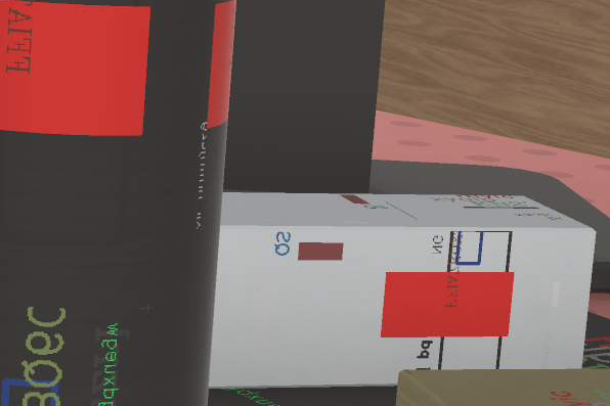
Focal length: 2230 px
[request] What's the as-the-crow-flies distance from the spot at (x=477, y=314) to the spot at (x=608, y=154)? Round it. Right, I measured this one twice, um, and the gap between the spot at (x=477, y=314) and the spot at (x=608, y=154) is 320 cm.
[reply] 320 cm
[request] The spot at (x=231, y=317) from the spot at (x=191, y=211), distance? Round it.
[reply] Roughly 11 cm
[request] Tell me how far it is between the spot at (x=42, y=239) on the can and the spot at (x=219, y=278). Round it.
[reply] Roughly 12 cm
